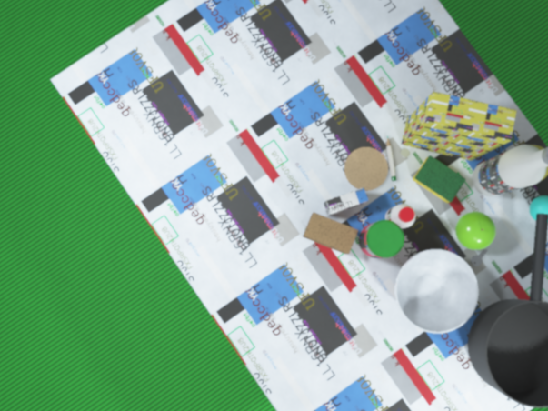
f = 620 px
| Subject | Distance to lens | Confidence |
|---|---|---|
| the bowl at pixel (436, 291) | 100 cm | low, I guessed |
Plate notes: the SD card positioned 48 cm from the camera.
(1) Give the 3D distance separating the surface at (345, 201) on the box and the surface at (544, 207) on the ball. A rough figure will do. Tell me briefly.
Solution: Roughly 41 cm in a straight line.
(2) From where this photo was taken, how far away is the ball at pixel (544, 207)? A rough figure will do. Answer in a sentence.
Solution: Its depth is about 125 cm.
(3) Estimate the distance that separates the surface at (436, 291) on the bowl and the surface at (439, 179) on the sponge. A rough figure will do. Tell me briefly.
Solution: Estimated: 23 cm.
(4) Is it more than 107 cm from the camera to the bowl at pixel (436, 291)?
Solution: yes
